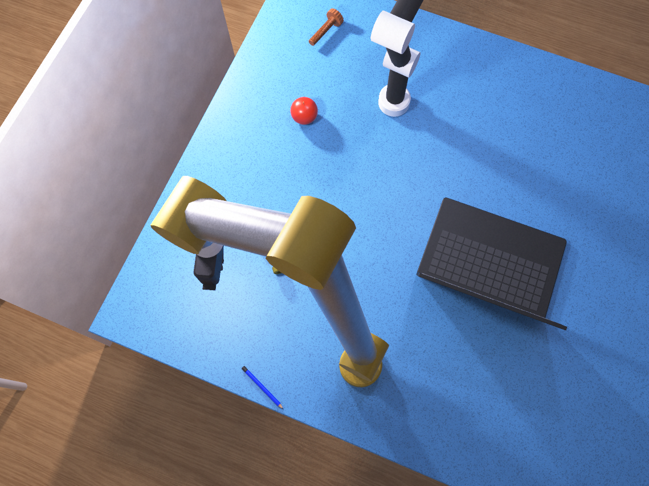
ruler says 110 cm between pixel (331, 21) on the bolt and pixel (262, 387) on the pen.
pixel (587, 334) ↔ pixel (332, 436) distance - 118.8 cm
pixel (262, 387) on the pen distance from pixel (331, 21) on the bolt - 110 cm
